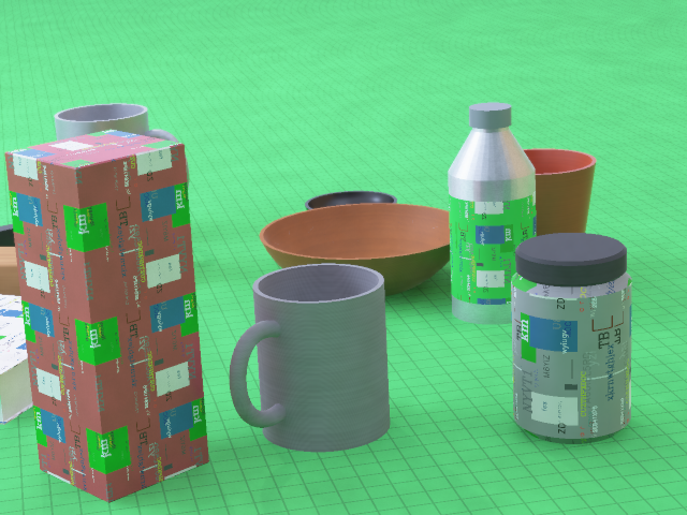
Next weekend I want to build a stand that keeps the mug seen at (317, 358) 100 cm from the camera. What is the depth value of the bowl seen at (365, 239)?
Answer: I'd estimate 126.8 cm.
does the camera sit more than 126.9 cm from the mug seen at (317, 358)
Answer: no
